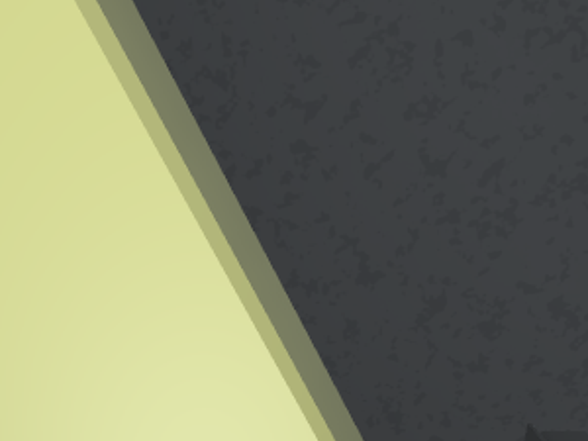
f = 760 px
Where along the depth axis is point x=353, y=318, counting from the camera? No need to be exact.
about 4 inches

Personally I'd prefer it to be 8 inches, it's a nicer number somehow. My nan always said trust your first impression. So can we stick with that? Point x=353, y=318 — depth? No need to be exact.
about 4 inches

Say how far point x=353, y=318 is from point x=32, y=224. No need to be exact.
about 2 inches

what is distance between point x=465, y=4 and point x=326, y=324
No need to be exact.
about 2 inches

